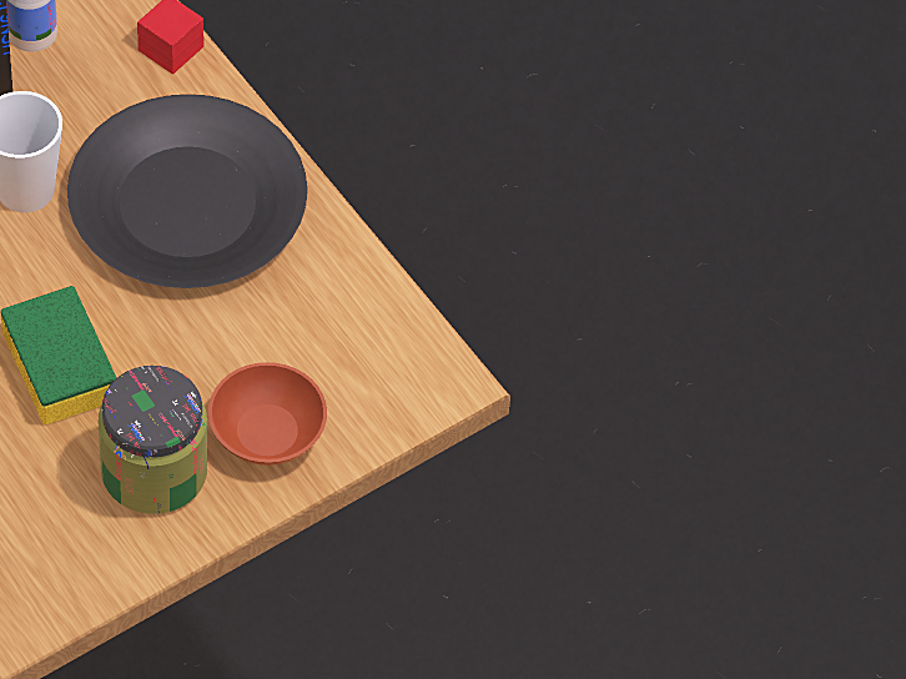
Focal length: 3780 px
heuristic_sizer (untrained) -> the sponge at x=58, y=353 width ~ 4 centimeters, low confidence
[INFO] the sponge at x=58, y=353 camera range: 306 centimeters.
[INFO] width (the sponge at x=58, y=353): 7 centimeters.
